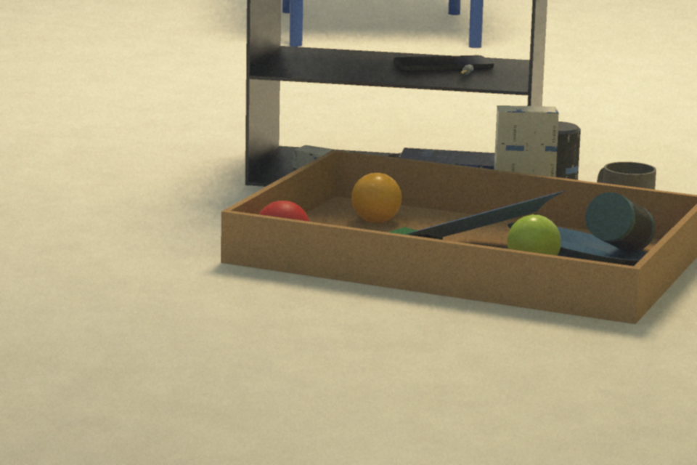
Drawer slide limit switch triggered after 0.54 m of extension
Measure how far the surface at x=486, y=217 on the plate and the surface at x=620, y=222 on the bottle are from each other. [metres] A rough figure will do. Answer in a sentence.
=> From the surface at x=486, y=217 on the plate to the surface at x=620, y=222 on the bottle it is 0.2 m.
